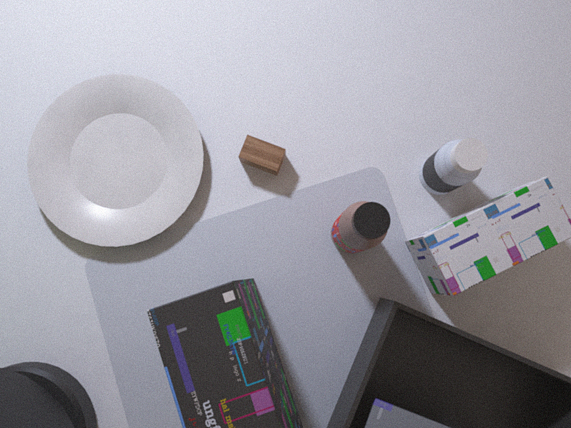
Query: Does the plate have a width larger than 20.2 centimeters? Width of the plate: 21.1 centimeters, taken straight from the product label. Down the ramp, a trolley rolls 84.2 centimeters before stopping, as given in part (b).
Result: Yes
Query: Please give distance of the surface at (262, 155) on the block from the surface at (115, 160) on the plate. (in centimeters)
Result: 18.3
